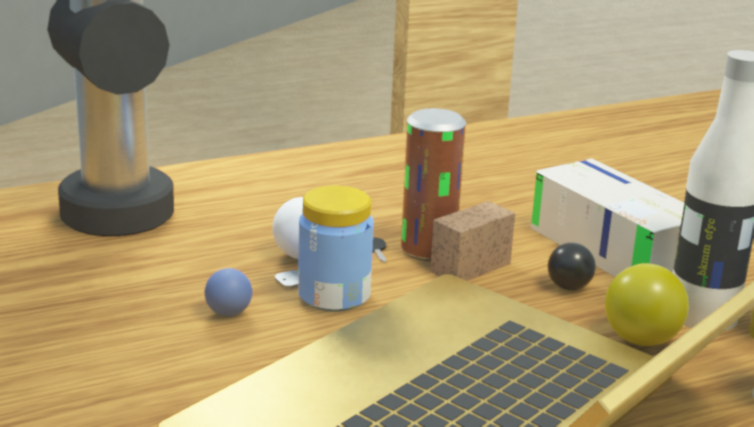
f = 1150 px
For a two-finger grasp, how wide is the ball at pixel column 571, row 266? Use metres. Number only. 0.042
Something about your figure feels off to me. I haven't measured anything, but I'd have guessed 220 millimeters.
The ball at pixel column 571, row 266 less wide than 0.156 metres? yes
